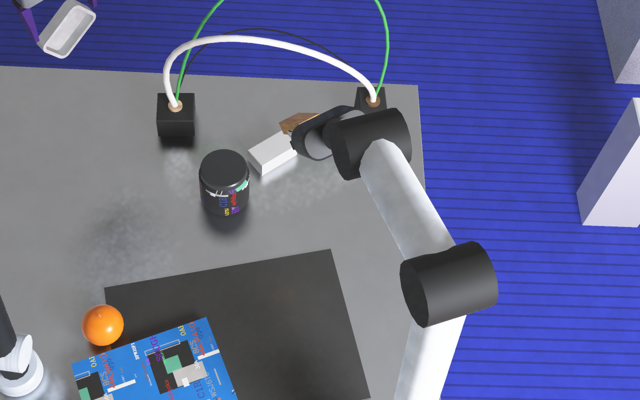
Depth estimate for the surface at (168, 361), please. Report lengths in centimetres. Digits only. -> 142.3
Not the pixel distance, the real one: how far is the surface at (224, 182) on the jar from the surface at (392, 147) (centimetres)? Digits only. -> 57
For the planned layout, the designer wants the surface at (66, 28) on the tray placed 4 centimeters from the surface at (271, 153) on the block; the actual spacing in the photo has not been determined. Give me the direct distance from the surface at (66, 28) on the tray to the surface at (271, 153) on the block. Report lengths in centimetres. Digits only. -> 43
